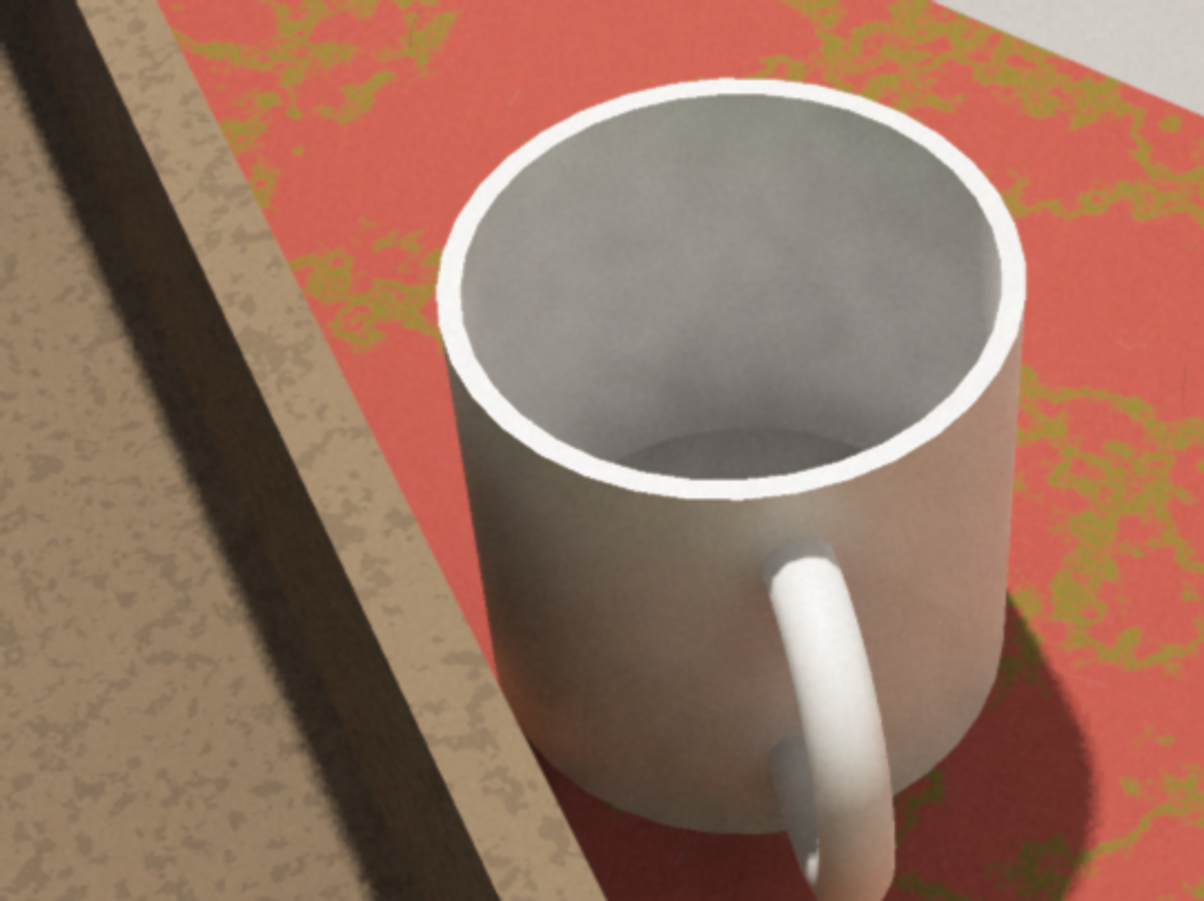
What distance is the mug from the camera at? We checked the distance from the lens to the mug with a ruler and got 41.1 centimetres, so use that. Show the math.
Depth = 41.1 cm (from the question)
No estimate is needed, so the answer is 41.1 cm.
